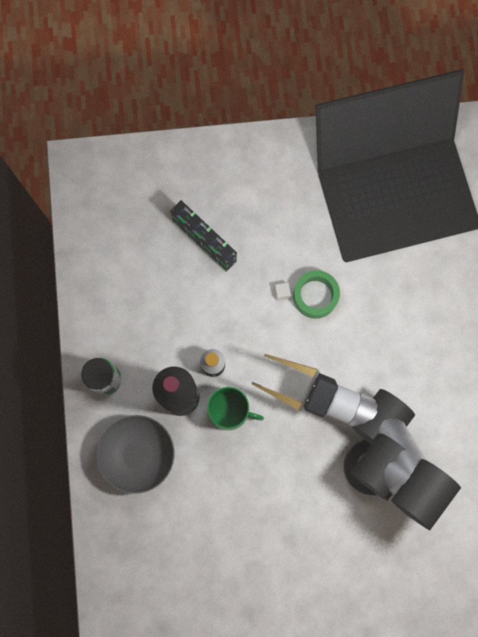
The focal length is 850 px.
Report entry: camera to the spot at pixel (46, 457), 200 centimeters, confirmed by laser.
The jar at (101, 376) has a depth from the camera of 157 centimeters.
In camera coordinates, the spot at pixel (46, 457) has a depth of 200 centimeters.
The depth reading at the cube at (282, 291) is 168 centimeters.
